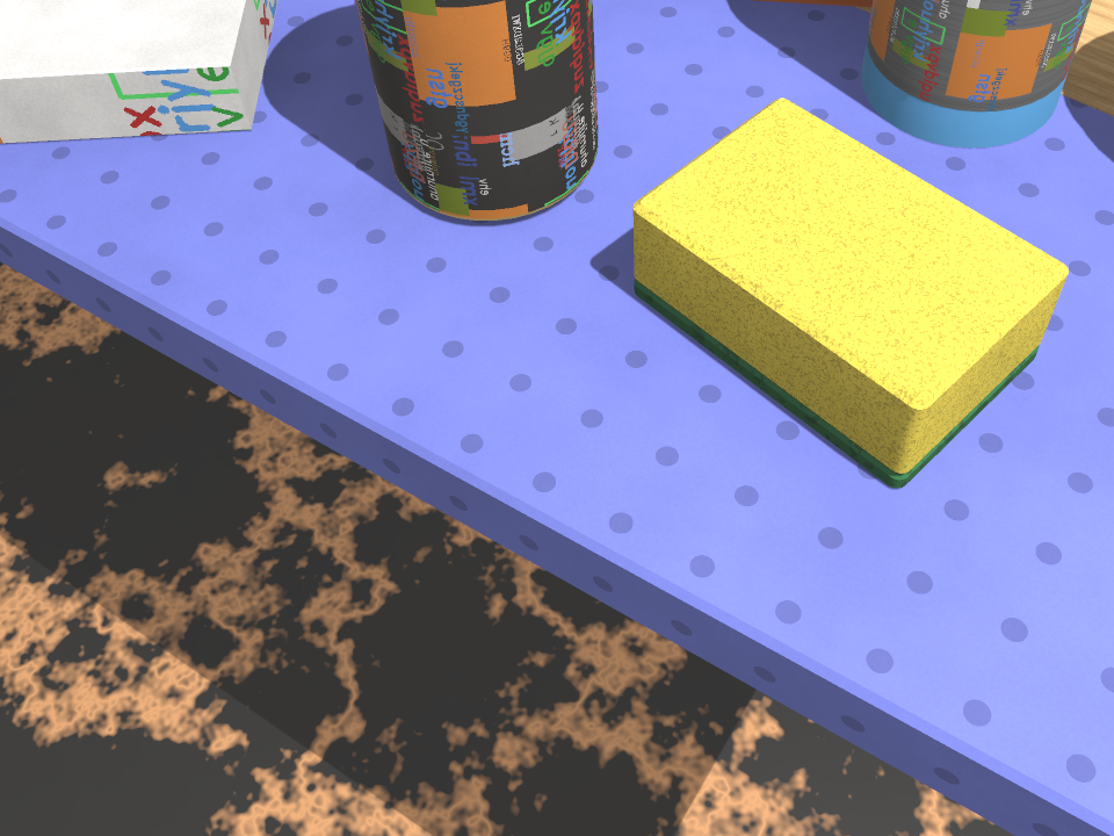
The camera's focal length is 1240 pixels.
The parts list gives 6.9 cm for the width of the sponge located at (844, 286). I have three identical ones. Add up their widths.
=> 20.7 cm
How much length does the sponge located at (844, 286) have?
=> 10 cm
